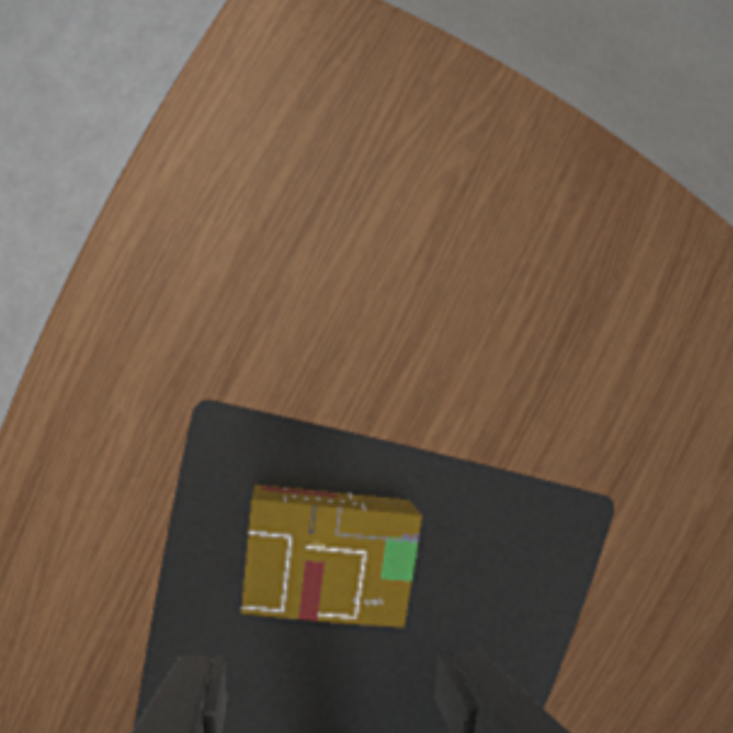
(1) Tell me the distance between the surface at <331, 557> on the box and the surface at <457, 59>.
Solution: 13.1 in.
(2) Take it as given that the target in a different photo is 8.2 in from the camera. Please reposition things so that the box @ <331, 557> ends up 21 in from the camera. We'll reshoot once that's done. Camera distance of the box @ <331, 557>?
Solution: 14.2 in.
